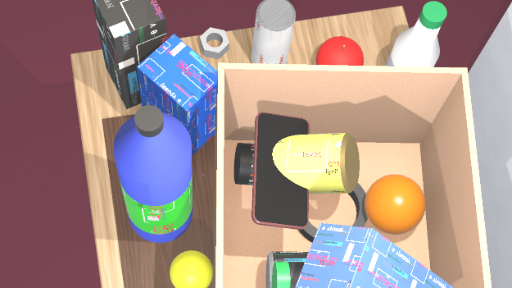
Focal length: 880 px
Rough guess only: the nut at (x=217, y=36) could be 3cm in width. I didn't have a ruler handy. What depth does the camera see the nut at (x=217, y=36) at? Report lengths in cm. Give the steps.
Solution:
True span ≈ 4.2 cm
Endpoints: (200, 43), (228, 43)
Span in pixels = 228 − 200 = 28 px
Depth = focal length × true span ÷ span in pixels = 880 × 4.2 ÷ 28 = 132.0 cm
